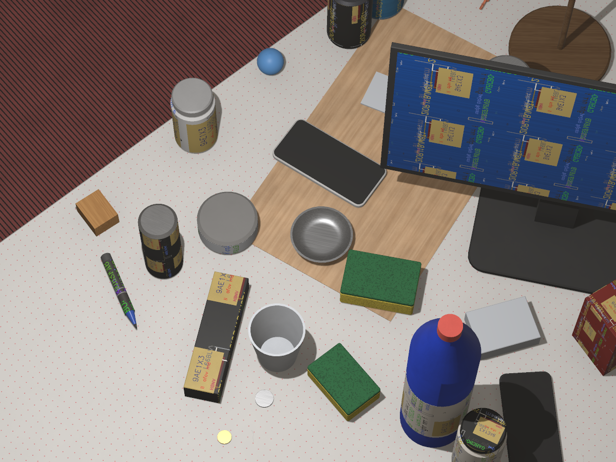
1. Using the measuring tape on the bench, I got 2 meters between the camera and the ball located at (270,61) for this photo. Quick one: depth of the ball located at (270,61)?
That's given as 2 meters.
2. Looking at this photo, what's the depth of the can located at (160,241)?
The depth is 1.82 meters.
